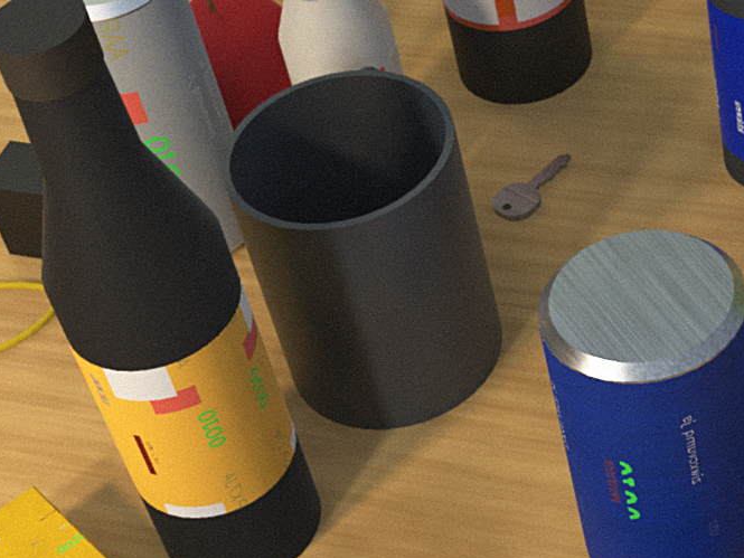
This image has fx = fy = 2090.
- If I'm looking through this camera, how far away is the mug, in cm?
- Measured from the camera, the mug is 73.6 centimetres away.
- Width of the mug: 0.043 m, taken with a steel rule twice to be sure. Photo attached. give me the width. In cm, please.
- Measured across, the mug comes to 4.3 centimetres.
